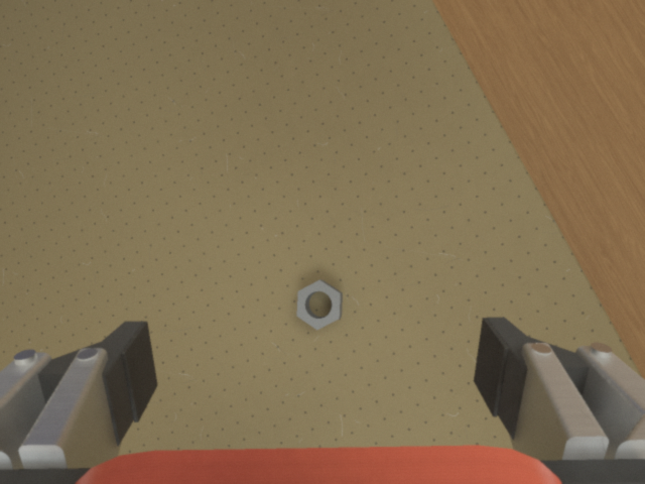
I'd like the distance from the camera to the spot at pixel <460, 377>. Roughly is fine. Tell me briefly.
Somewhere near 31 centimeters.
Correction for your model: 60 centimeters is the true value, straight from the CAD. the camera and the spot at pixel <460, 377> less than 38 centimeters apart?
no
